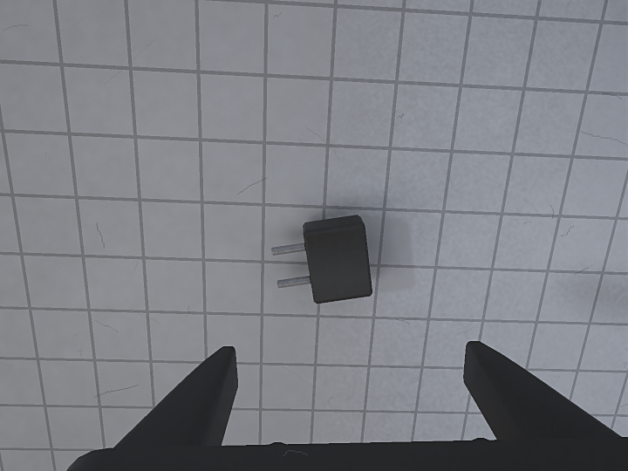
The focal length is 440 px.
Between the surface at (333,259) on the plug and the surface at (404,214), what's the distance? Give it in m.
about 0.049 m

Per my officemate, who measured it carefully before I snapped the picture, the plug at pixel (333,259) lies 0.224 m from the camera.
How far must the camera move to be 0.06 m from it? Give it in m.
0.164 m

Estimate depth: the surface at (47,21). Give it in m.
about 0.206 m

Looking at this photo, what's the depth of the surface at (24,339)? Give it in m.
about 0.254 m

